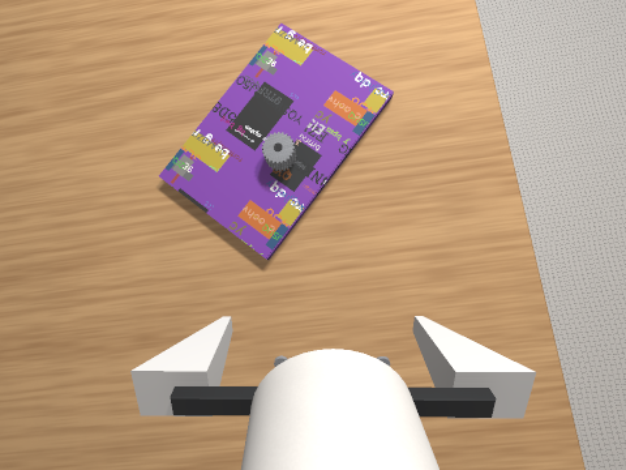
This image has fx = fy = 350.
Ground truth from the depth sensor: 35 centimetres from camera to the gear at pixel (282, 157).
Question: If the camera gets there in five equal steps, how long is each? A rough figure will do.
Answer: 7 centimetres

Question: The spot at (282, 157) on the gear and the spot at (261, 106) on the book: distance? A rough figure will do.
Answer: 8 centimetres

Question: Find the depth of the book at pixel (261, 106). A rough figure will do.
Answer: 39 centimetres

